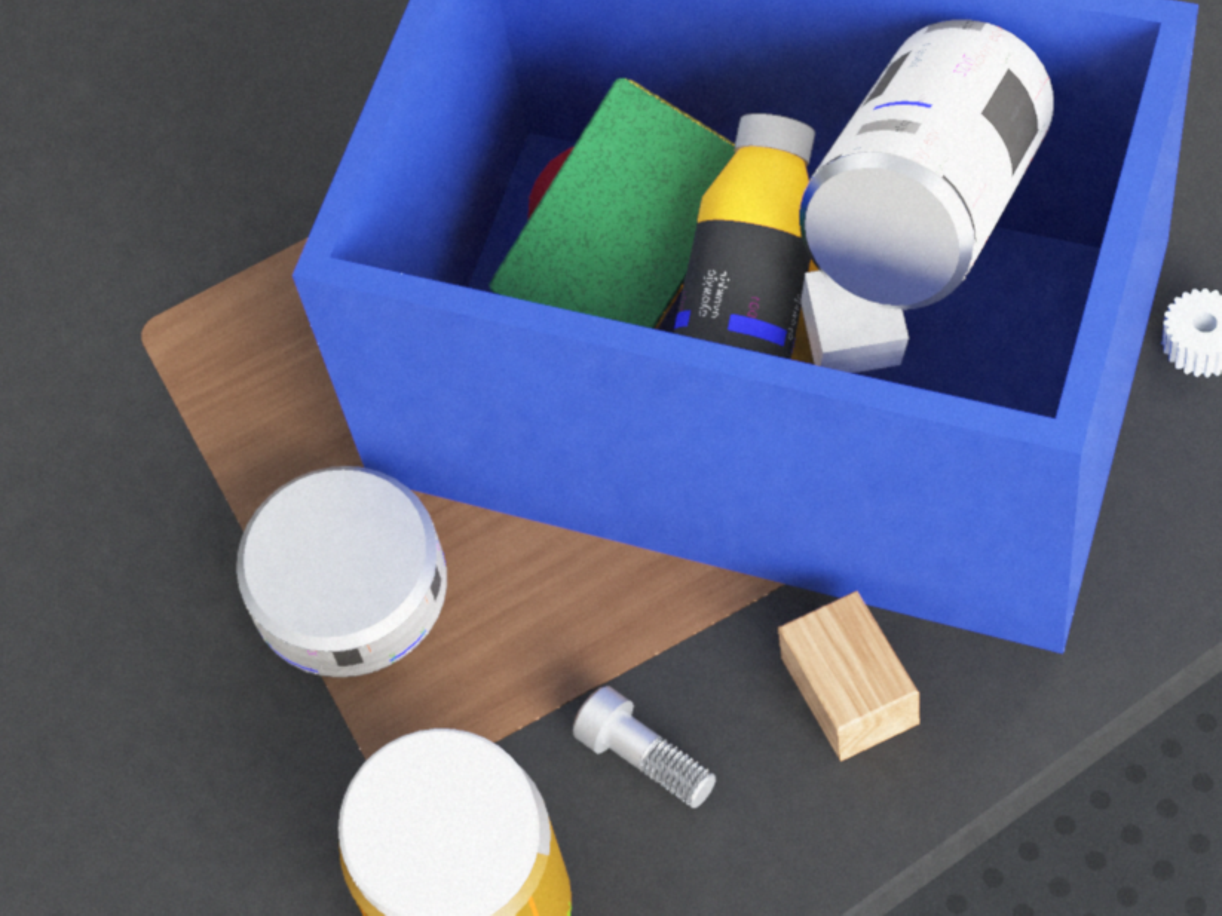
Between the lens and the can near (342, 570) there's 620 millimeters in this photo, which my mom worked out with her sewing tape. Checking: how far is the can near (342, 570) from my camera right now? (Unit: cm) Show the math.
Distance from the camera ≈ 62.0 cm (from the question)
Answer: 62.0 cm
